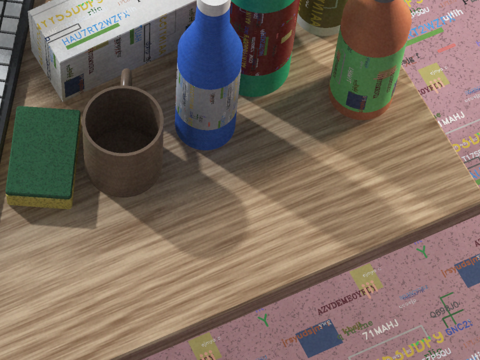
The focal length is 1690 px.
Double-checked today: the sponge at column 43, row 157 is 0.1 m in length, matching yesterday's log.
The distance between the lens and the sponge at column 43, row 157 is 1.62 m.
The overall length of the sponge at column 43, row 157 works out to 0.1 m.
